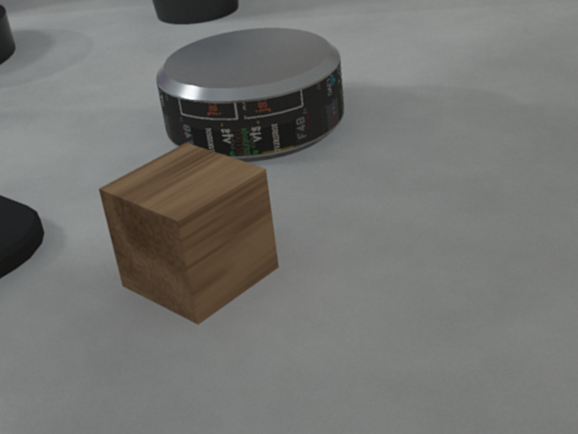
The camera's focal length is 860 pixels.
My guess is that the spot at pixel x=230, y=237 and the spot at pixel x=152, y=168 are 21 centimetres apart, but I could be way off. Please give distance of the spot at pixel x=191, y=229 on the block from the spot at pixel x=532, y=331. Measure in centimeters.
10.8 cm
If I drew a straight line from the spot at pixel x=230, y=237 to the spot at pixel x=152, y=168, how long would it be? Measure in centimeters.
3.8 cm
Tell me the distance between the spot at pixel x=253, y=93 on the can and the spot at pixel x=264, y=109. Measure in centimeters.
0.8 cm
